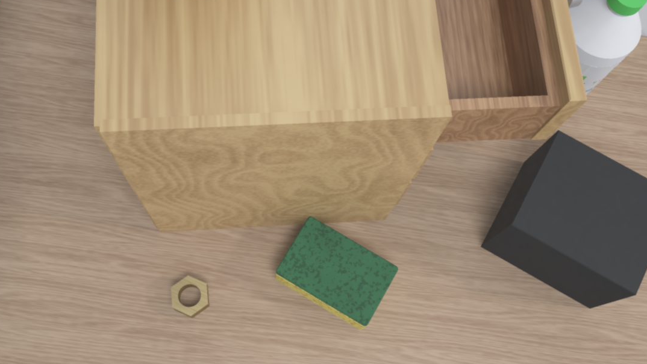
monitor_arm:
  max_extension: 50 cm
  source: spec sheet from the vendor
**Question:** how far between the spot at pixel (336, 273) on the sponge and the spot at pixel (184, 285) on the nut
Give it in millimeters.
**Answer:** I get 139 millimetres.

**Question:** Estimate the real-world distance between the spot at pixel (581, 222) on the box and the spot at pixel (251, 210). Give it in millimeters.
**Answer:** Just about 283 millimetres.

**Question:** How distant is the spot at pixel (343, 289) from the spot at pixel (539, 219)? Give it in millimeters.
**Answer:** Around 180 millimetres.

